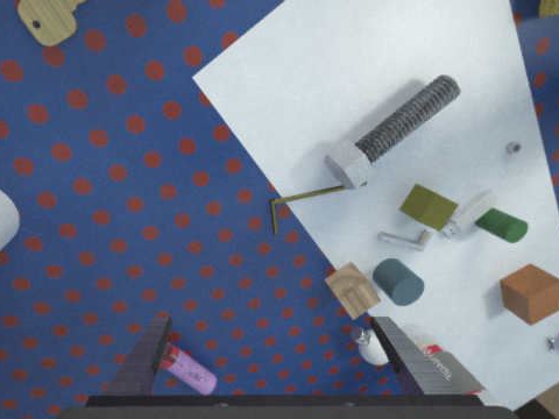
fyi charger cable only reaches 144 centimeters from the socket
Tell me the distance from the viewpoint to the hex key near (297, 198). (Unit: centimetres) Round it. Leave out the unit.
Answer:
25
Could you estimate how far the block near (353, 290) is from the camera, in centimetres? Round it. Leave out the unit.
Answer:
27
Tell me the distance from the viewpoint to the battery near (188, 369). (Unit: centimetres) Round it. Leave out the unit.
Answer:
27
